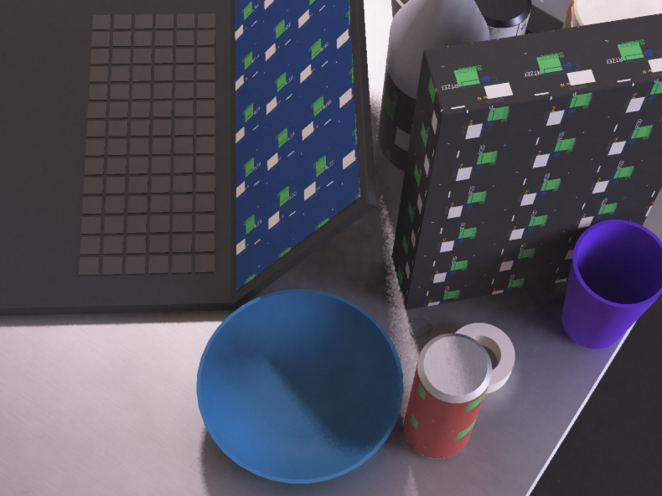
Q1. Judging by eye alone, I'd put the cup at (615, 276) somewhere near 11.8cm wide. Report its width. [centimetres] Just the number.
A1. 7.2

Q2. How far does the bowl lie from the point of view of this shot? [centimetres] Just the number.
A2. 106

